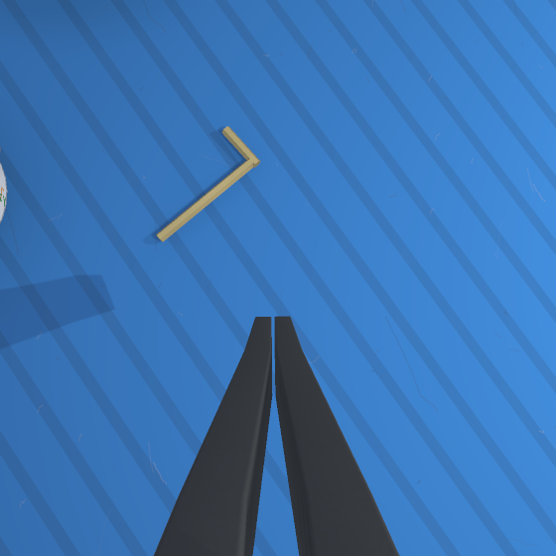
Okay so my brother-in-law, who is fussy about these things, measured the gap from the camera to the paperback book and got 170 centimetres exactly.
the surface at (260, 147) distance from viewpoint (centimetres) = 22
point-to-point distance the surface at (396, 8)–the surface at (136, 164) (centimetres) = 19
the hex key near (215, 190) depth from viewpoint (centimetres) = 21
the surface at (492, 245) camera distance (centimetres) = 22
